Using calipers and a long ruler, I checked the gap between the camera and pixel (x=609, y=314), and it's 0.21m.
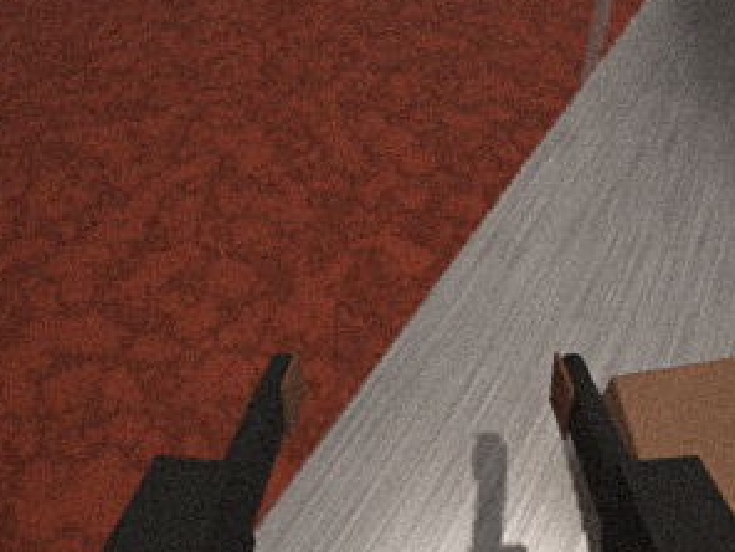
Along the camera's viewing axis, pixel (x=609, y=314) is 0.21m out.
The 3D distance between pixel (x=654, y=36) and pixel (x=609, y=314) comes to 0.266m.
